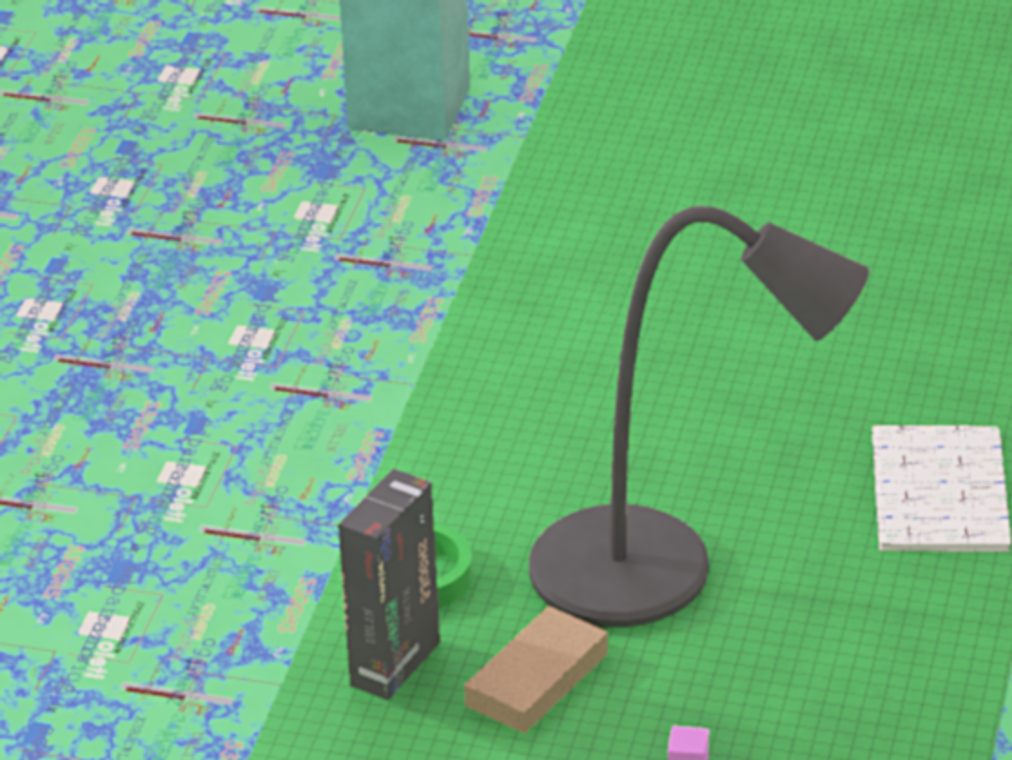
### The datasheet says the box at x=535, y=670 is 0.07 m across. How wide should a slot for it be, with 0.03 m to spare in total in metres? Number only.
0.1

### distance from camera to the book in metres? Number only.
3.46

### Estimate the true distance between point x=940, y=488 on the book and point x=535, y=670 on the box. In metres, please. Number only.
0.47

